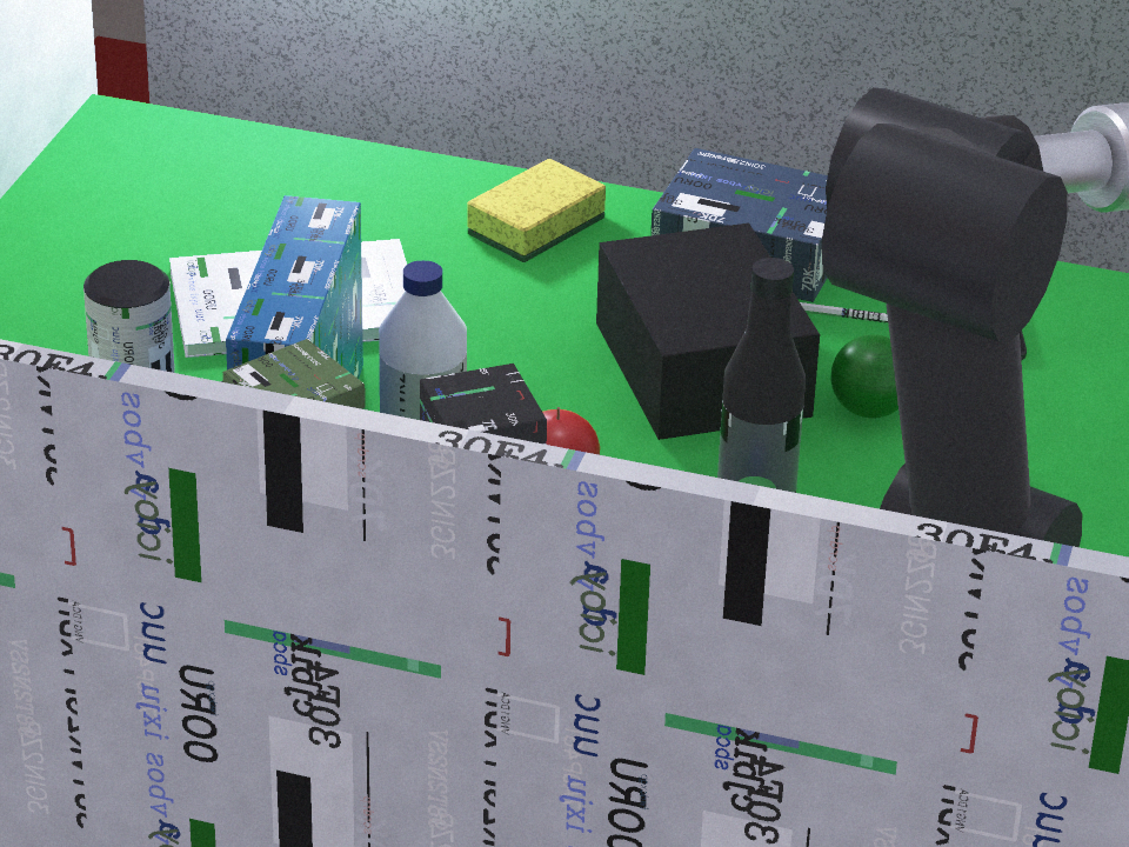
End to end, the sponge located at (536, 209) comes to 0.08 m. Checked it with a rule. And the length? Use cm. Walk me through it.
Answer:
Real size ≈ 8.0 cm (from the question)
No estimate is needed, so the answer is 8.0 cm.
